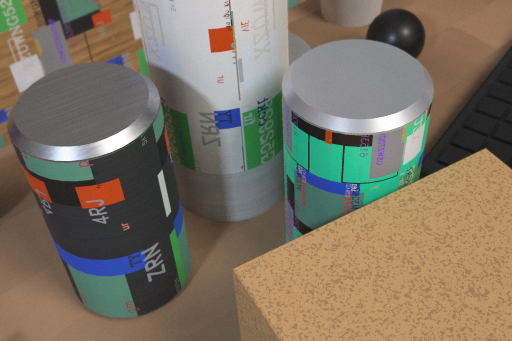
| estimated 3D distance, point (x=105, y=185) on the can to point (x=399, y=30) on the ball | 0.269m |
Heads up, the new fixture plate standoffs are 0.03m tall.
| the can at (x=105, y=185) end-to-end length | 0.132m |
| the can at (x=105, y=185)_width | 0.064m |
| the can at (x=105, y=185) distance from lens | 0.274m |
